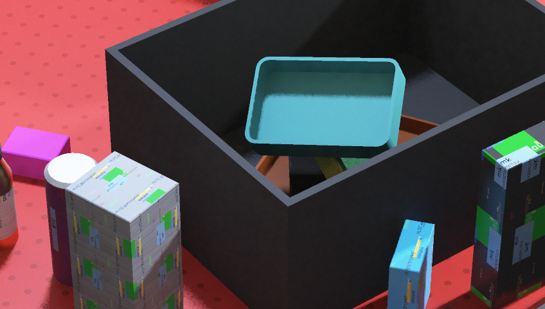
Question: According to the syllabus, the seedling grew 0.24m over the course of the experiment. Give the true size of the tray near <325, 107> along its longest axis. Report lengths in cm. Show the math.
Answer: Distance: about 197.5 cm
Edges: (249, 106), (401, 108)
Size in the image = sqrt((401 - 249)^2 + (108 - 106)^2) = 152 px
Focal length: about 2020 px
Physical size = distance * size in the image / focal length = 197.5 * 152 / 2020 = 14.9 cm
